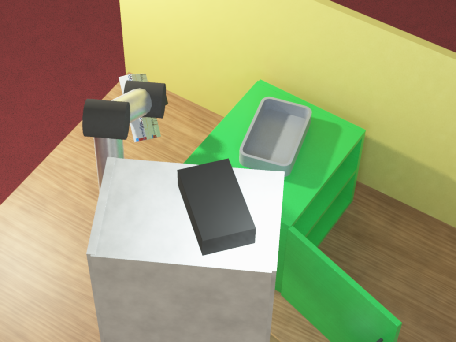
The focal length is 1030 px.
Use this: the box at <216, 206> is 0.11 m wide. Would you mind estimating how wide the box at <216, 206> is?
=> 0.11 m
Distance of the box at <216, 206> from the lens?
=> 1.92 m
